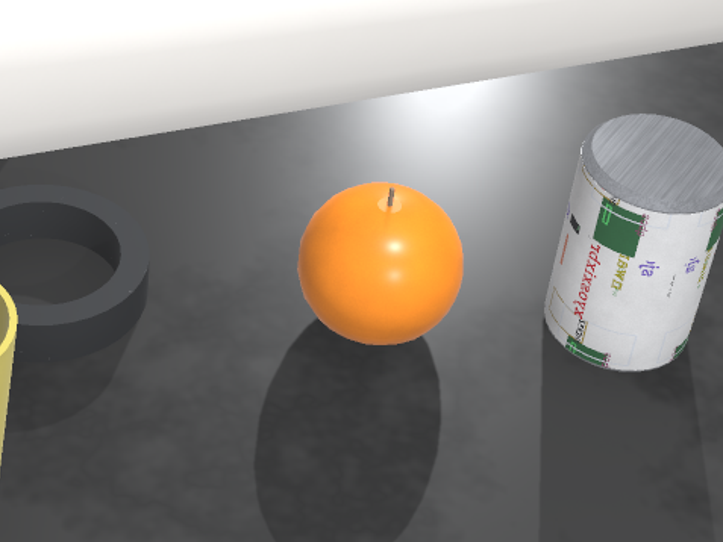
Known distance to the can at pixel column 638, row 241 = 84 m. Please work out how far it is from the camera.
Roughly 83.6 centimetres. The 84 m figure must have the wrong number or unit.
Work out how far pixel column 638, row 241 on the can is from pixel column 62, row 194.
approximately 28.9 centimetres
